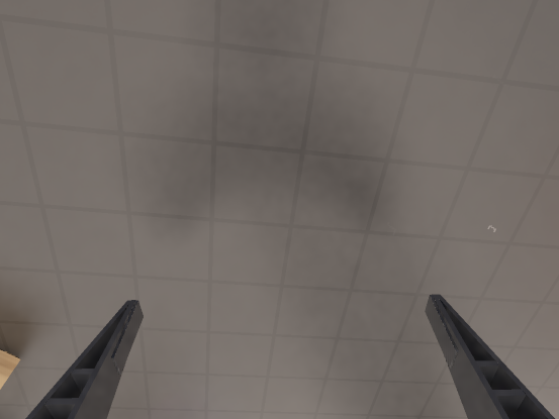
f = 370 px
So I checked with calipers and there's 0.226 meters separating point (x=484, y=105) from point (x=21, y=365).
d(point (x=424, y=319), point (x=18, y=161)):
0.175 meters
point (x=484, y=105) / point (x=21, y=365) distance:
0.226 meters
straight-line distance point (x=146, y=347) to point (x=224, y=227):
0.078 meters
